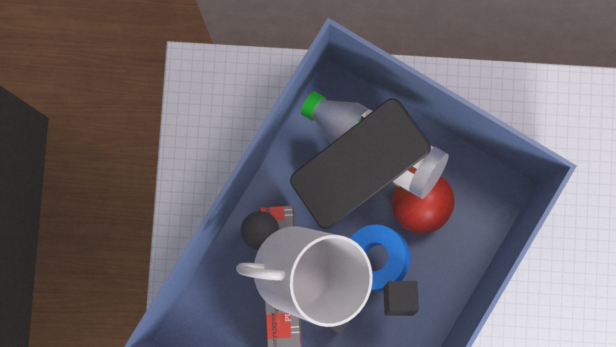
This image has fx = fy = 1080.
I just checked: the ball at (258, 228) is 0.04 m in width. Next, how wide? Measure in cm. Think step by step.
Physical size ≈ 4.0 cm (as stated)
There's nothing to calculate: the width is 4.0 cm.
